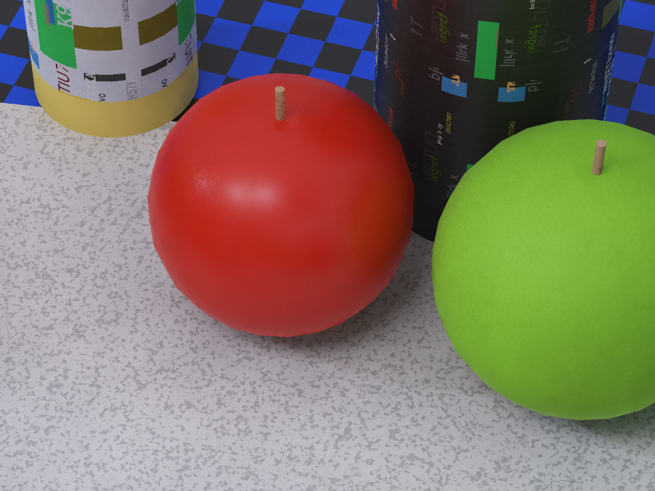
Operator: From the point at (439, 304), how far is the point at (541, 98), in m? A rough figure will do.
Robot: 0.06
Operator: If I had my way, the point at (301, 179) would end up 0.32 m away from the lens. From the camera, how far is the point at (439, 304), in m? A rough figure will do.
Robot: 0.58
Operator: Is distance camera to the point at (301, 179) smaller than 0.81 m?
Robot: Yep
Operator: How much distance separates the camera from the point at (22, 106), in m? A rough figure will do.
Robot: 0.67
